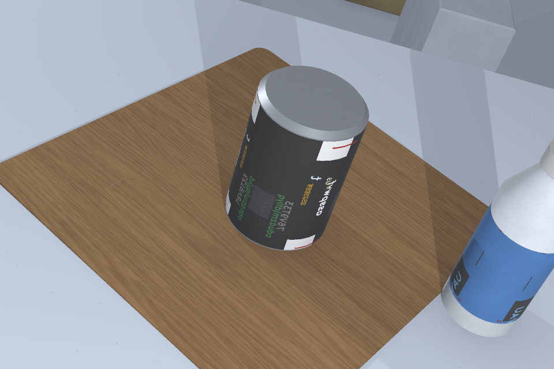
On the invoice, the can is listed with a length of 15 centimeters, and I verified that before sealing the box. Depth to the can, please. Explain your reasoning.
True size = 15.0 cm (from the question)
Edge pixels: (265, 247), (324, 70)
Size in the image = √((324 − 265)² + (247 − 70)²) = 187 px
Focal length ≈ 880 px
Distance from the camera = focal length × true size / size in the image = 880 × 15.0 / 187 = 70.6 cm
